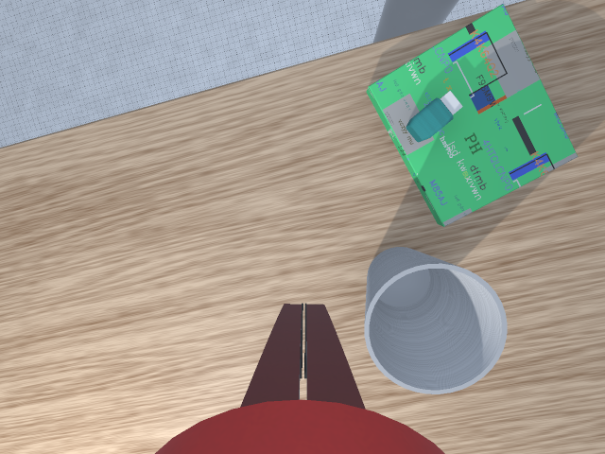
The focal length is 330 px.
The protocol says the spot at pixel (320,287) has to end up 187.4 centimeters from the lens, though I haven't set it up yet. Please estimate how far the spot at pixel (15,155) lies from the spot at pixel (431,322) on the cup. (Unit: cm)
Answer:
about 42.7 centimeters
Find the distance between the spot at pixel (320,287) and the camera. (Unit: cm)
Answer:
about 32.6 centimeters
